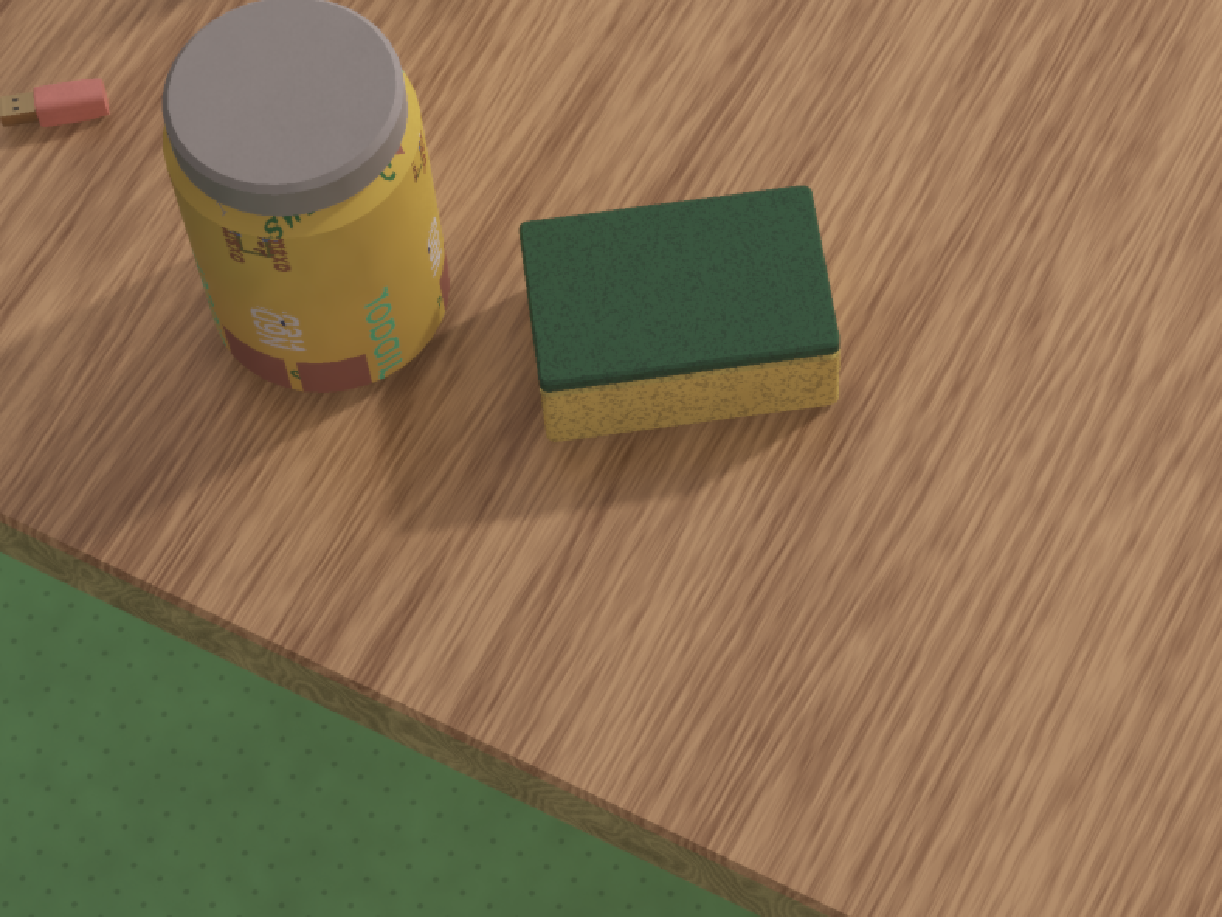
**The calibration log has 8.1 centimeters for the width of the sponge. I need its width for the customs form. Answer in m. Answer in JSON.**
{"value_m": 0.081}

